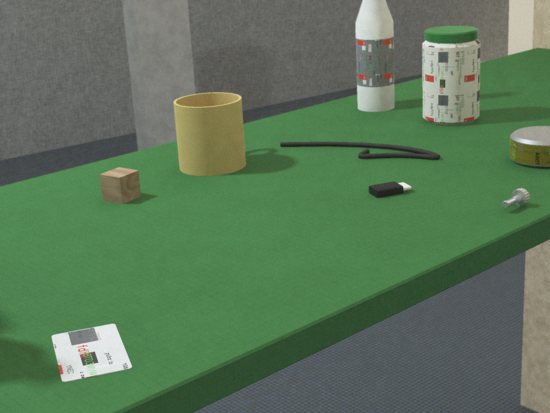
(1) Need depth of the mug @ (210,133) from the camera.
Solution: 1186 millimeters.
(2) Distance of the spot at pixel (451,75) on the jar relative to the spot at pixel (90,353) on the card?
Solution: 787 millimeters.
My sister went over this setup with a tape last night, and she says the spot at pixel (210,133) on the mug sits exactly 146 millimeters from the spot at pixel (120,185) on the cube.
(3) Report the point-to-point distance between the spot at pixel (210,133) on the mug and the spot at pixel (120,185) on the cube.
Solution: 146 millimeters.
